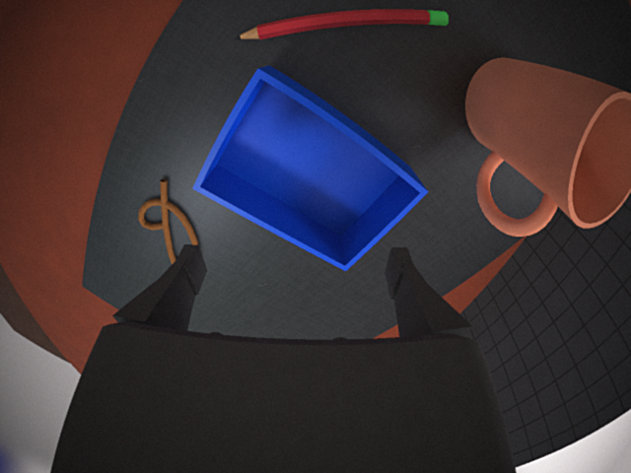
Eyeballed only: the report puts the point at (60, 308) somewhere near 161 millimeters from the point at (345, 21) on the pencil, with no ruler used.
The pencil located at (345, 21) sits 122 millimeters from the camera.
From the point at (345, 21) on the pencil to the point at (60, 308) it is 575 millimeters.
